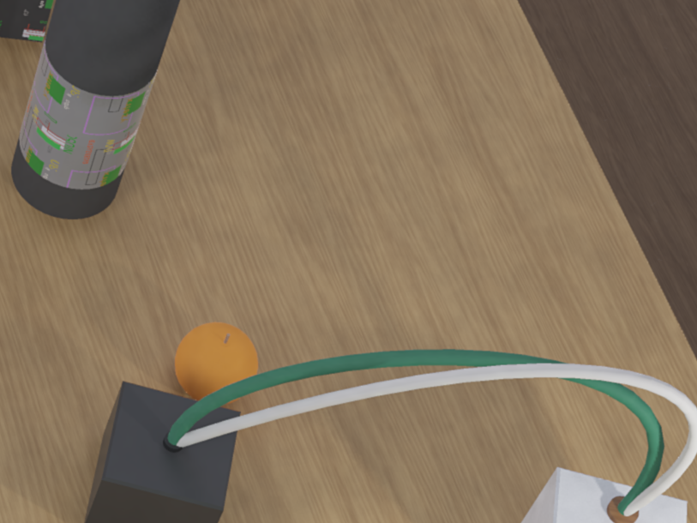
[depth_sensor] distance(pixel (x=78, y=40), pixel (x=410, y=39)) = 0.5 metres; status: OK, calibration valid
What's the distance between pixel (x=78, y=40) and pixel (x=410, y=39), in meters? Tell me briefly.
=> According to the information above, 0.5 metres.
